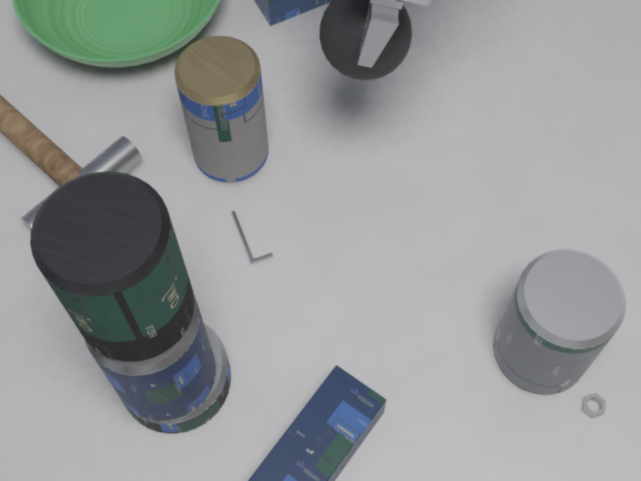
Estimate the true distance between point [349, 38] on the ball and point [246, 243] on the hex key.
Approximately 209 mm.

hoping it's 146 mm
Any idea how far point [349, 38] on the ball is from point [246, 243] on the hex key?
Approximately 209 mm.

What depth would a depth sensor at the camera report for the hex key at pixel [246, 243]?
Approximately 758 mm.

